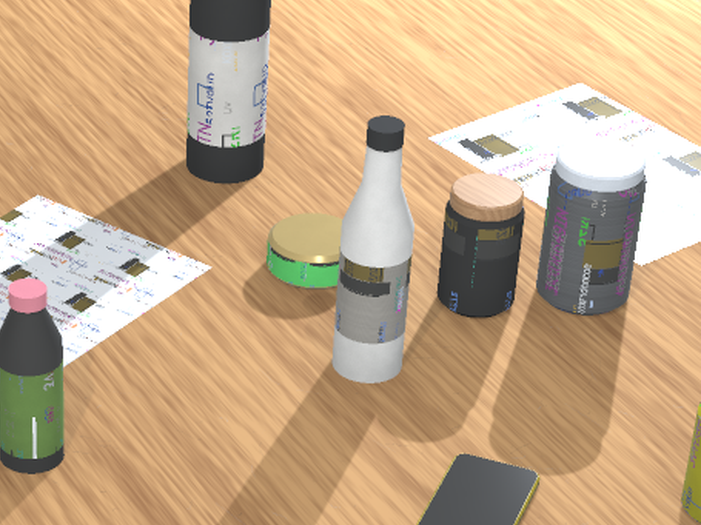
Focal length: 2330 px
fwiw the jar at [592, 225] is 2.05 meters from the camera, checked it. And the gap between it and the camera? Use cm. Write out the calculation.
Distance from the camera ≈ 205.0 cm (as stated)
There's nothing to calculate: the depth is 205.0 cm.
